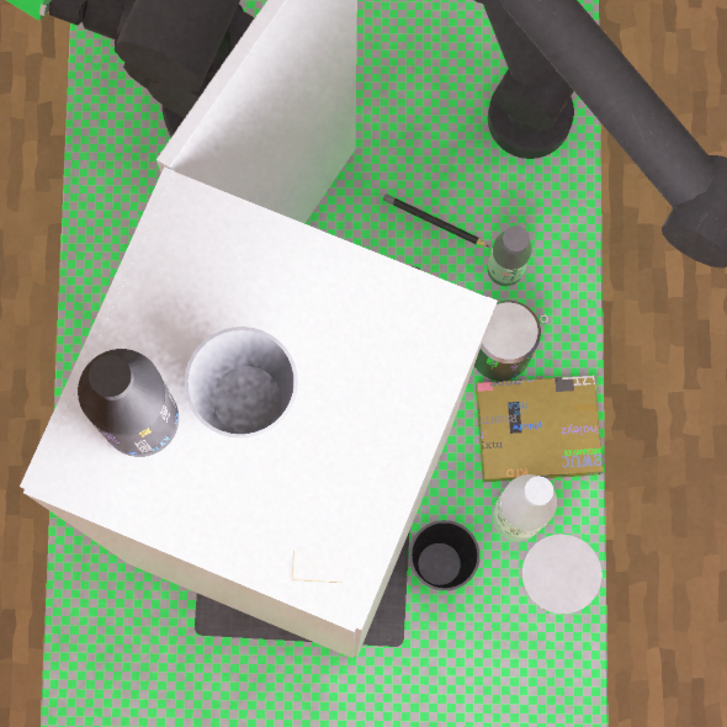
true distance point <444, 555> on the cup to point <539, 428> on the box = 0.19 m
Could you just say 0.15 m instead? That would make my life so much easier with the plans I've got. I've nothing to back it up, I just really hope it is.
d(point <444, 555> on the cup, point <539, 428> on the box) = 0.19 m
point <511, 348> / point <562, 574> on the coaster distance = 0.28 m
